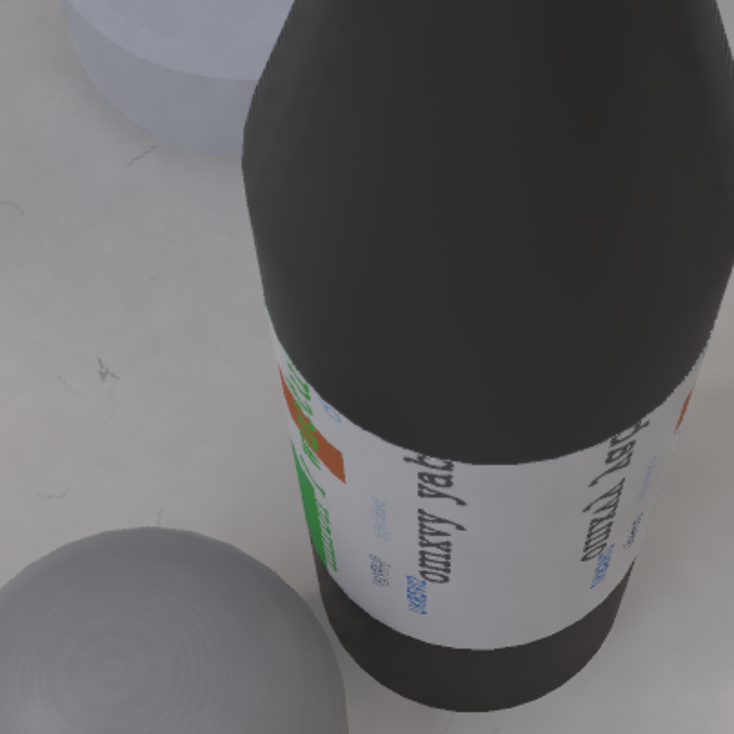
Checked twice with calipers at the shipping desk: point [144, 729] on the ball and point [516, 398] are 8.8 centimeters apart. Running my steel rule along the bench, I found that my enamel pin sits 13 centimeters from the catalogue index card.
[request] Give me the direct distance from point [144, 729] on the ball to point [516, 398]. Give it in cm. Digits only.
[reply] 8.8
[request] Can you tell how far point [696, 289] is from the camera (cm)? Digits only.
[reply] 18.1
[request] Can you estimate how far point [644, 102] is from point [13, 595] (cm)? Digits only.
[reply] 14
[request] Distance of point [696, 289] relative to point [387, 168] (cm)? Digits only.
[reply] 4
